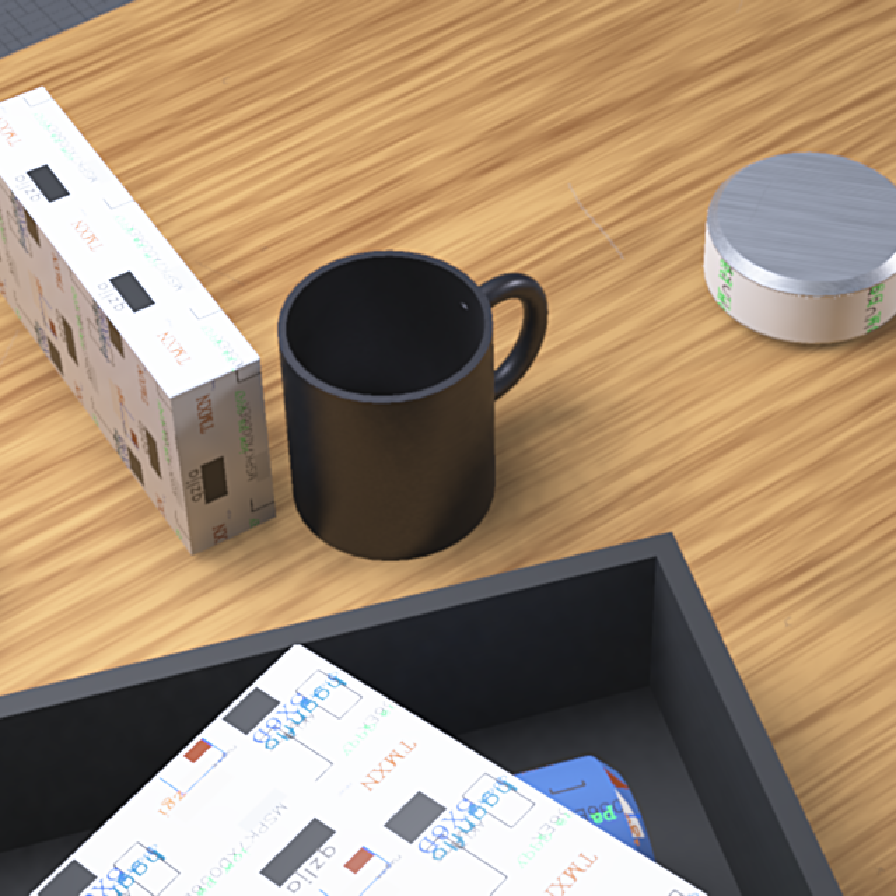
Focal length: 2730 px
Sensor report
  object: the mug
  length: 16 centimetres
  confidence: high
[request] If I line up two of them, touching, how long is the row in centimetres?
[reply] 32
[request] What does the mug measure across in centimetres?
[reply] 11.1
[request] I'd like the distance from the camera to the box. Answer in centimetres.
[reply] 137.1
